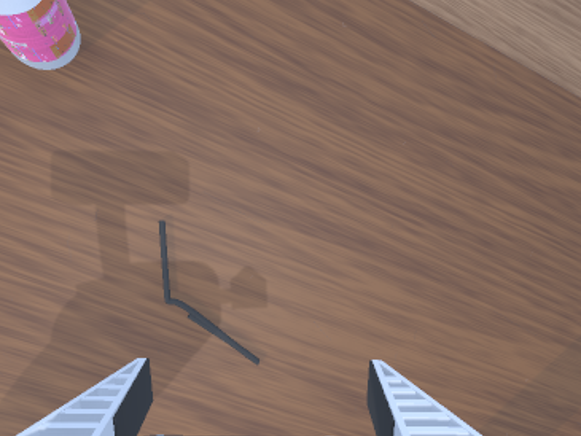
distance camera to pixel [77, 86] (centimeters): 36.5
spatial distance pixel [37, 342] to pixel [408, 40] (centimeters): 46.2
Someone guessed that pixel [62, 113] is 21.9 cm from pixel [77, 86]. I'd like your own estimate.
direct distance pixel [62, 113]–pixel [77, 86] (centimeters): 2.7
